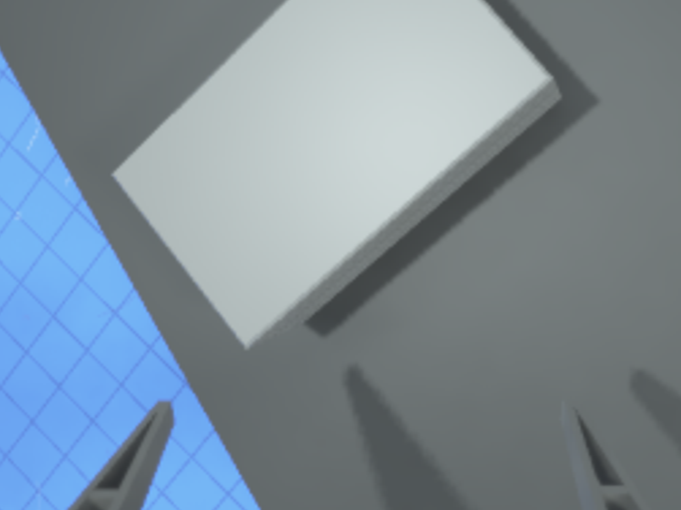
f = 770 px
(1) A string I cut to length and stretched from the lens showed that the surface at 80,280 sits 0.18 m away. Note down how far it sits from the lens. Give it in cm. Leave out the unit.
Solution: 18
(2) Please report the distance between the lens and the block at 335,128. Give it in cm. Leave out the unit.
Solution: 12.8
